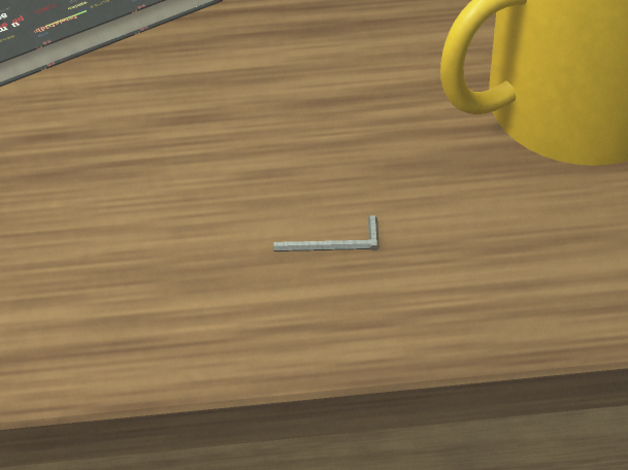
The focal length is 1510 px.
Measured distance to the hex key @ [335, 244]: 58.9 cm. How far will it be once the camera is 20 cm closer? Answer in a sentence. That comes to 38.9 cm.
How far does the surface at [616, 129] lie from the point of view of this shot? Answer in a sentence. The depth is 60.5 cm.
